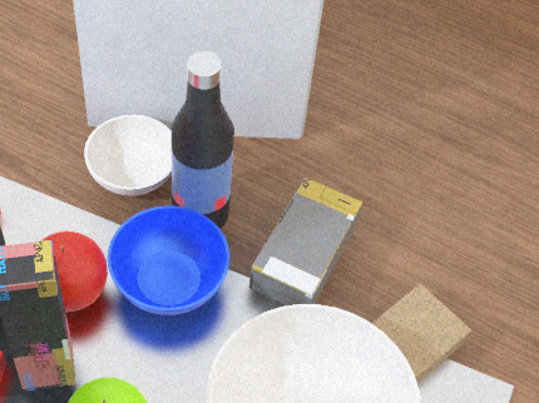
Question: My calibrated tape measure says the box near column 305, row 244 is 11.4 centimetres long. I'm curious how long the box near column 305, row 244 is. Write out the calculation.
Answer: Real span ≈ 11.4 cm (as stated)
There's nothing to calculate: the length is 11.4 cm.
